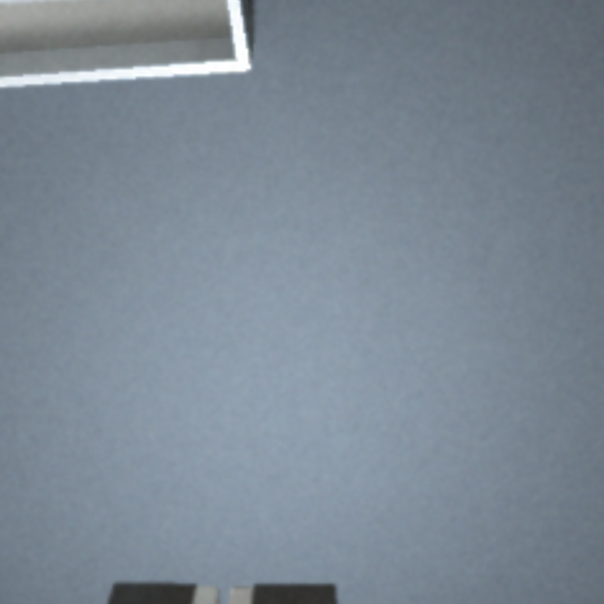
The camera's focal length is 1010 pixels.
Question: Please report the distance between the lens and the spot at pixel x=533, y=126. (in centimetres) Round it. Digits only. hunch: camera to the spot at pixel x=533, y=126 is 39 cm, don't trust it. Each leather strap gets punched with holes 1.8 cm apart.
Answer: 37

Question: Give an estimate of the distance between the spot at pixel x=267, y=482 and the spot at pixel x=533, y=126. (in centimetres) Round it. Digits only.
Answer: 23

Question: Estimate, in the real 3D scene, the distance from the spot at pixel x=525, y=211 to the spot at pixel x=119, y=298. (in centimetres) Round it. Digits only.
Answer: 17

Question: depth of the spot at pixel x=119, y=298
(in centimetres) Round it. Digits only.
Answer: 43

